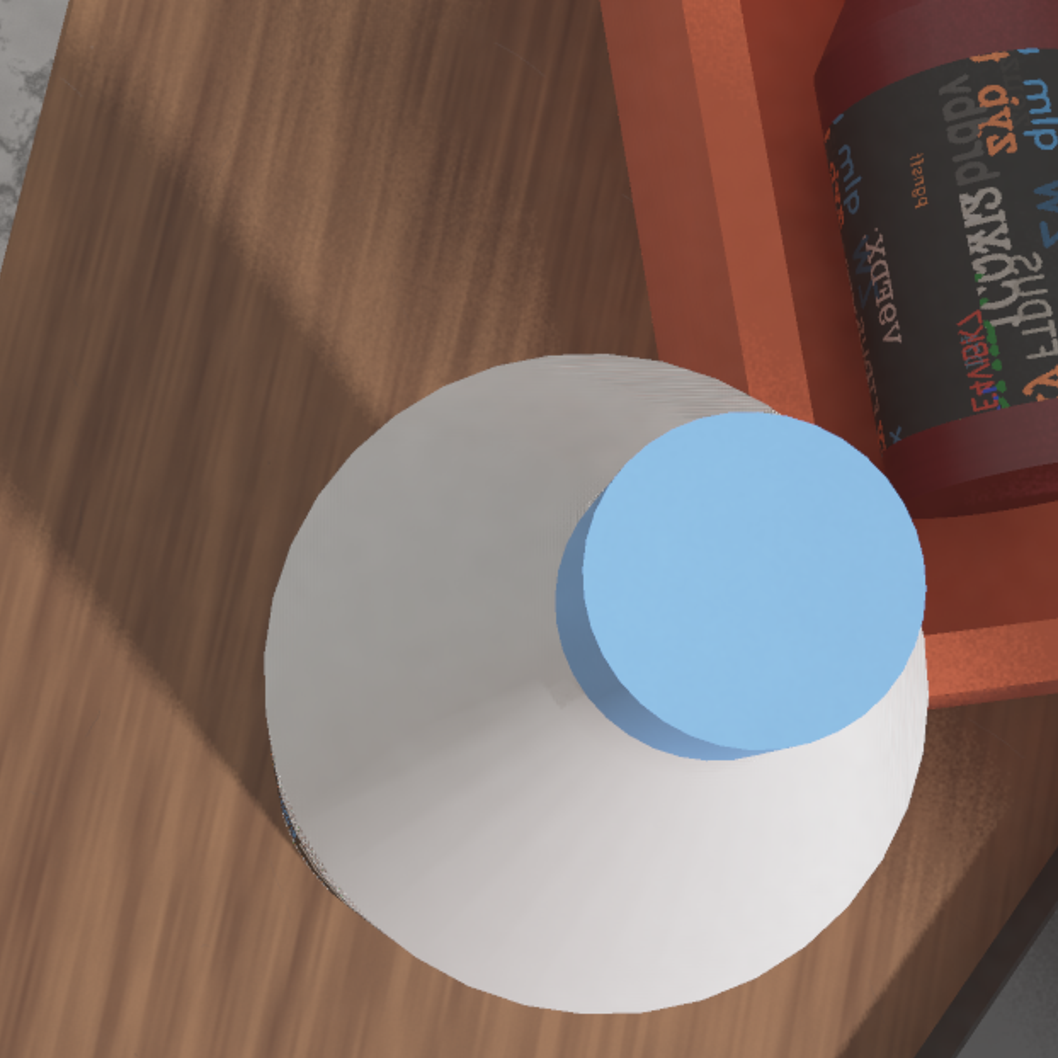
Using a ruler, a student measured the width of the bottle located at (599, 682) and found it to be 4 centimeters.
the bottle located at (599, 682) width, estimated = 4 centimeters
